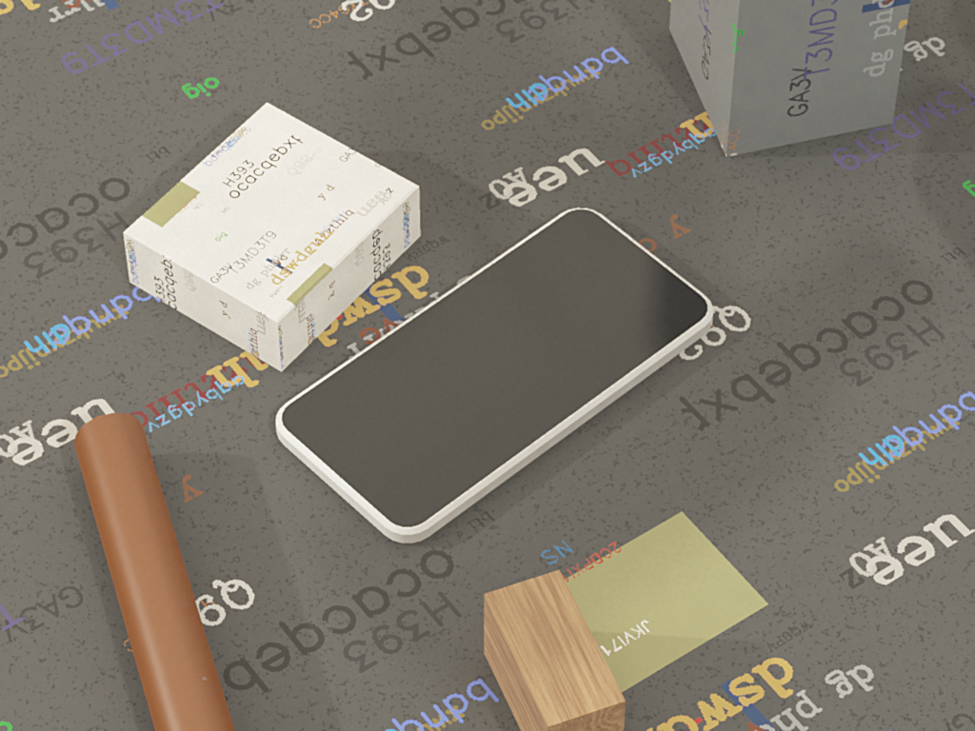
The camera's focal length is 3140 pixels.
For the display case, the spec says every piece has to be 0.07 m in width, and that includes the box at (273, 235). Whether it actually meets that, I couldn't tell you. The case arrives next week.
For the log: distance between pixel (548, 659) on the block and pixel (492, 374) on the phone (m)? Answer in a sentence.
It's about 0.146 m.
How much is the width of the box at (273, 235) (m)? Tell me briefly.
roughly 0.088 m
